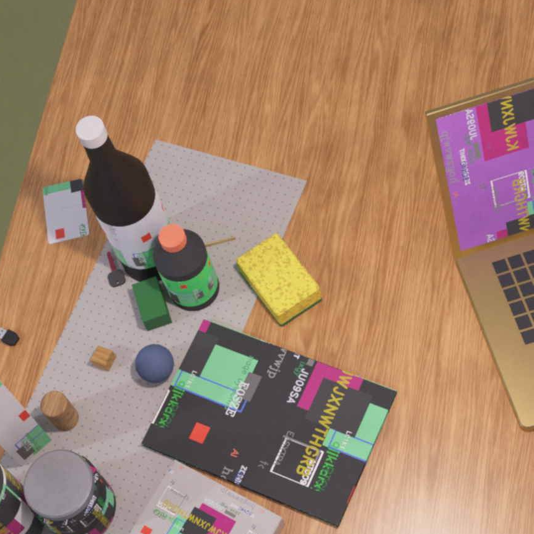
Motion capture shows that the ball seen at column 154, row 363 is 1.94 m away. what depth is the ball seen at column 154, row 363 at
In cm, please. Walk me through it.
Distance ~ 194.0 cm (from the question)
No estimate is needed, so the answer is 194.0 cm.
